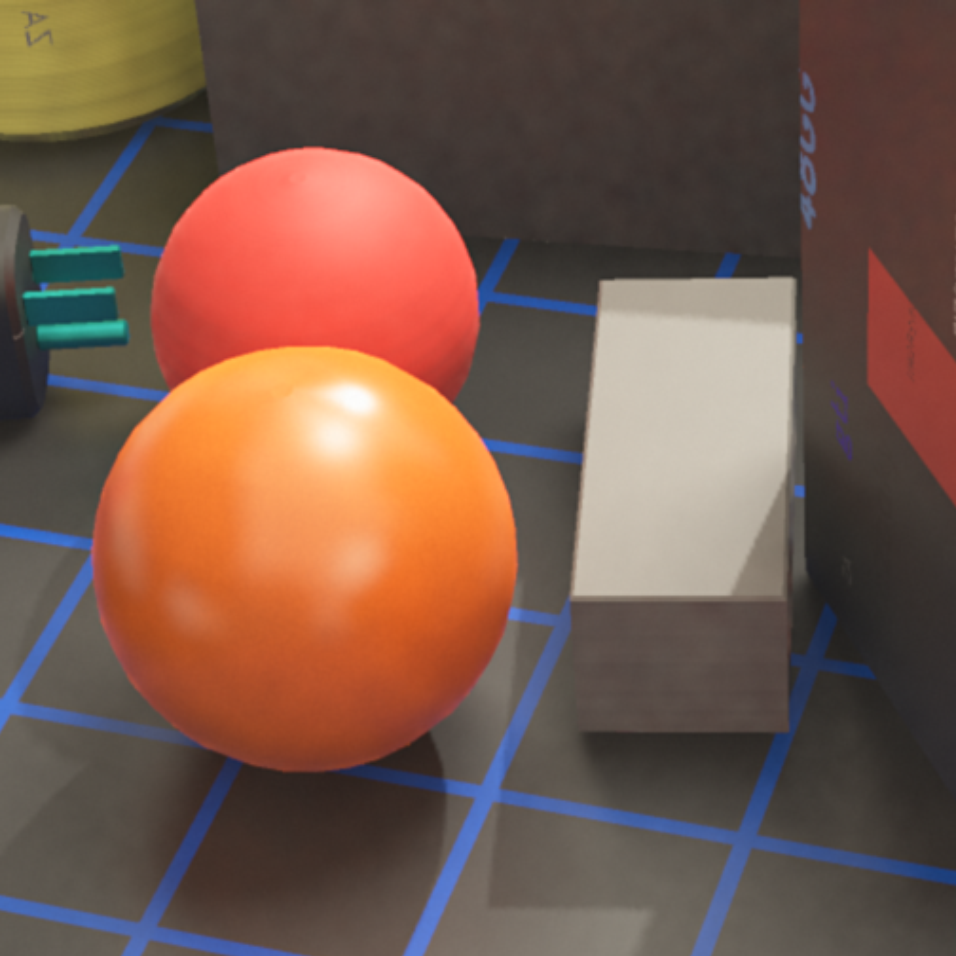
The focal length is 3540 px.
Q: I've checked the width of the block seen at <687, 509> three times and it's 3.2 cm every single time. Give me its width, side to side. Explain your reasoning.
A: Actual size = 3.2 cm (given)
No estimate is needed, so the answer is 3.2 cm.
